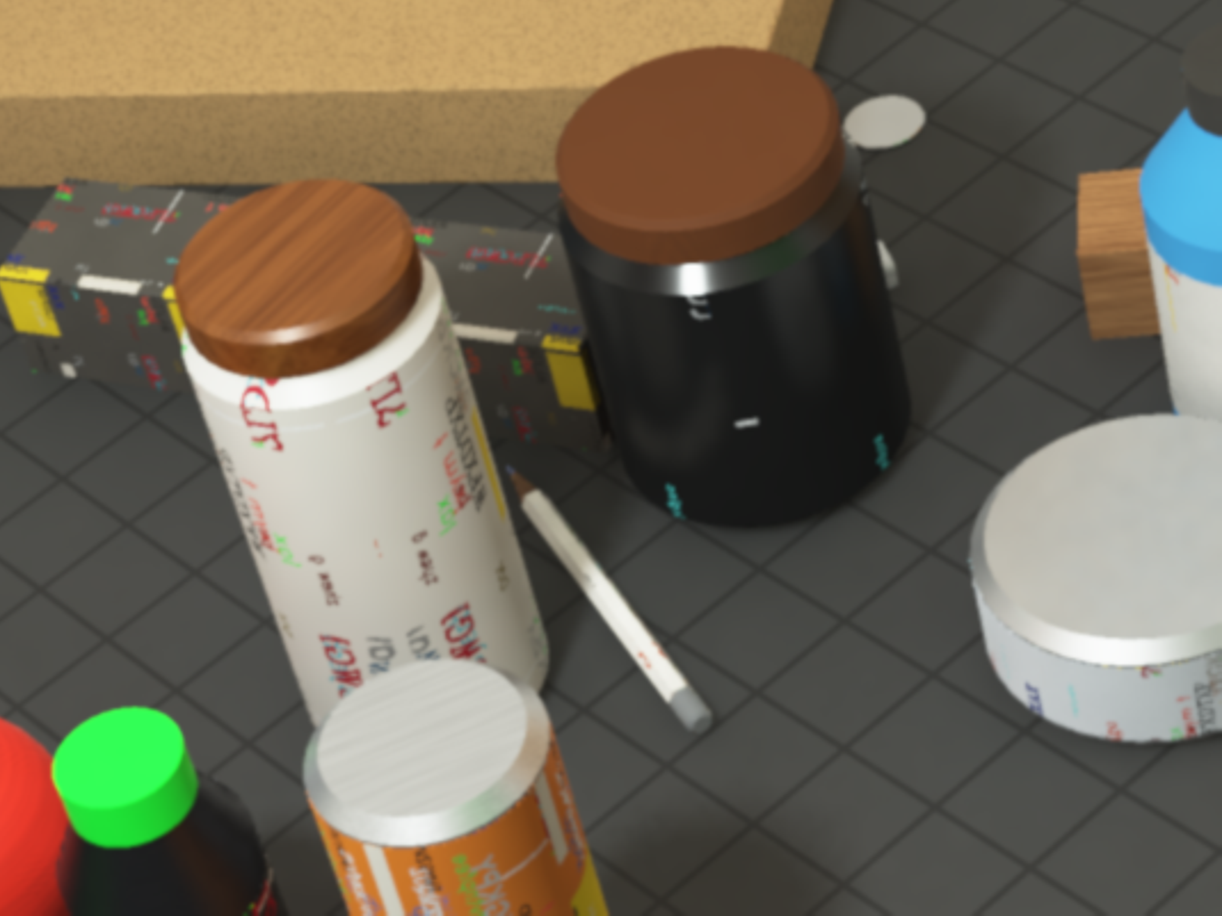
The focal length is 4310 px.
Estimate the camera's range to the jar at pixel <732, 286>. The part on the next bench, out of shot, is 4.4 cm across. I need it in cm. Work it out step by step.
True span ≈ 7.5 cm
Edges: (585, 324), (877, 250)
Span in pixels = √((877 − 585)² + (324 − 250)²) = 301 px
Depth = focal length × true span / span in pixels = 4310 × 7.5 / 301 = 107.4 cm
